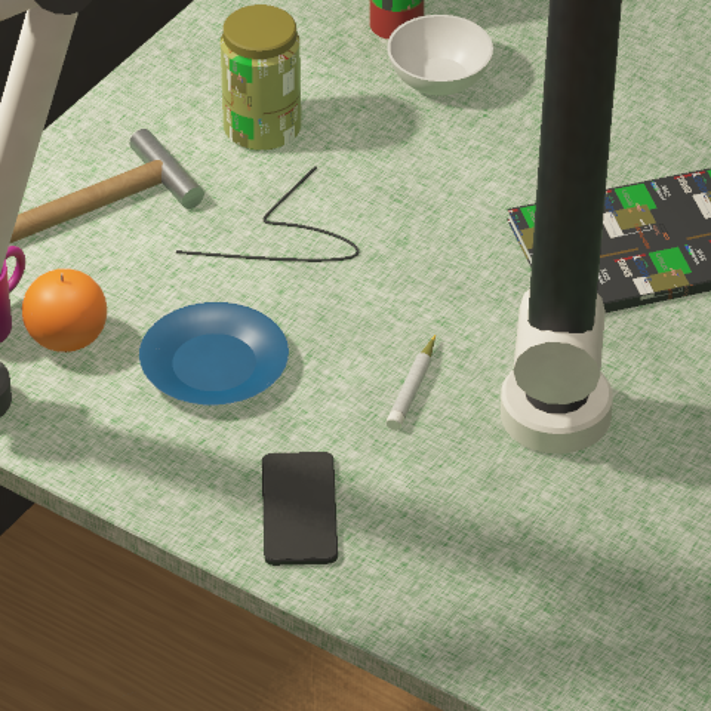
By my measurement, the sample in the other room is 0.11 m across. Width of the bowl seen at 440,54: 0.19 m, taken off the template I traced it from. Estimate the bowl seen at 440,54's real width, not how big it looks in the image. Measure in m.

0.19 m.

